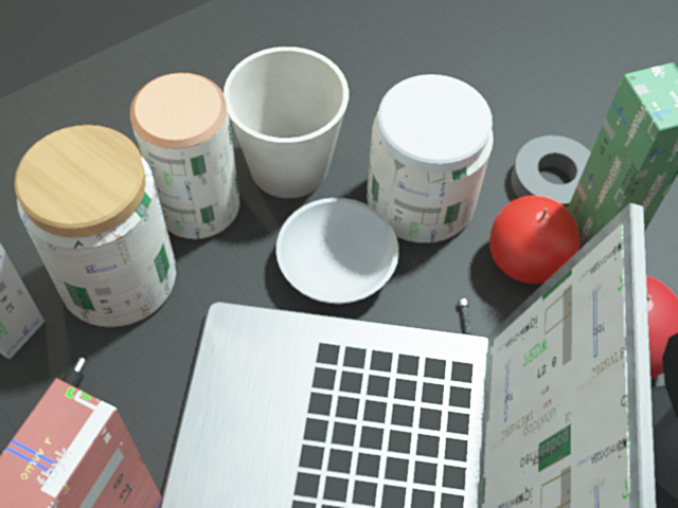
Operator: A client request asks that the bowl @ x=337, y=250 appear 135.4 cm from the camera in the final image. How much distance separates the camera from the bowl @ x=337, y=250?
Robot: 69.8 cm
